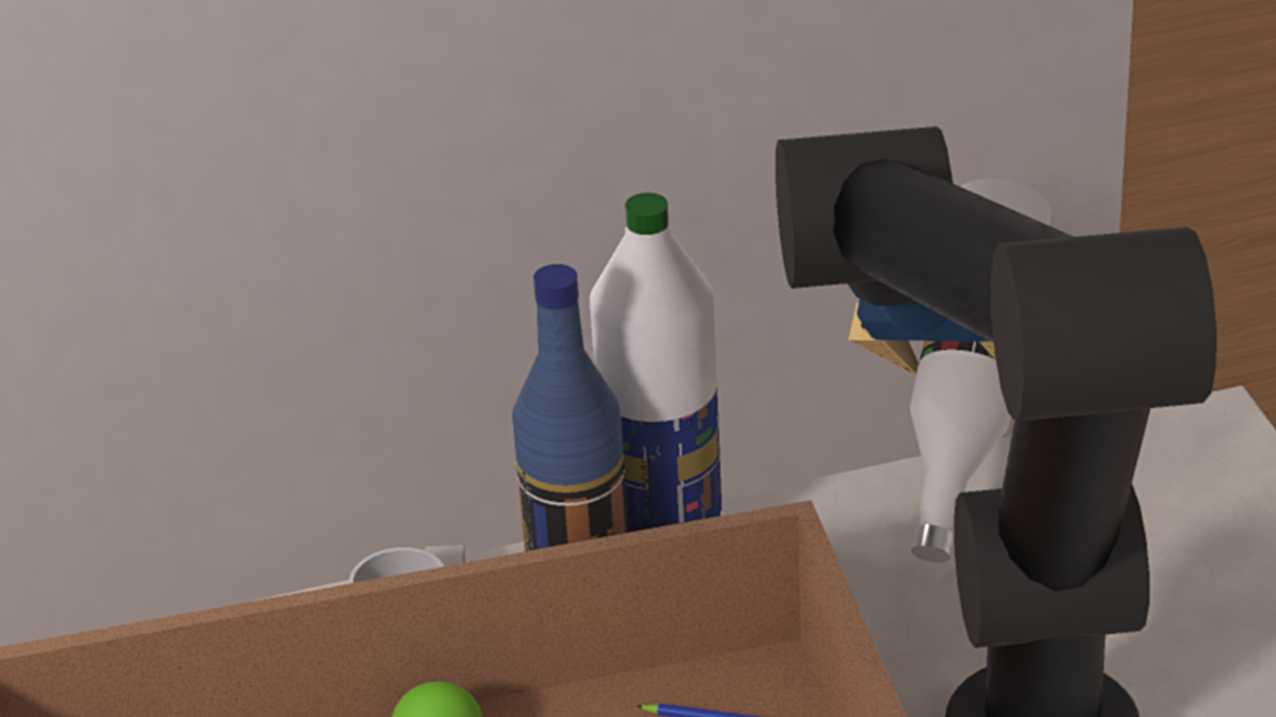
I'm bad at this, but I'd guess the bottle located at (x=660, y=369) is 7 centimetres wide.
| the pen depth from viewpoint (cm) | 215 |
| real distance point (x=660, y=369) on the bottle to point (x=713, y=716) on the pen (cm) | 25 |
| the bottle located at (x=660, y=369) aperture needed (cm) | 8 |
